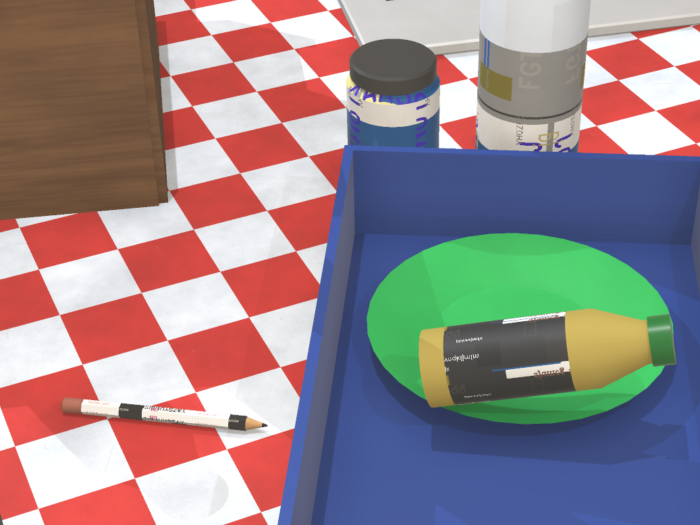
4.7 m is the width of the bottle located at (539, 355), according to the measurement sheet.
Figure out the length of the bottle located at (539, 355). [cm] 14.9 cm.
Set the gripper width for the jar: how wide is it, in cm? 6.9 cm.
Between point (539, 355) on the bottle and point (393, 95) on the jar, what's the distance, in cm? 29.1 cm.
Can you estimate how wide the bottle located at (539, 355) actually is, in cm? About 4.7 cm, going by the photo. Is 4.7 m a typo?
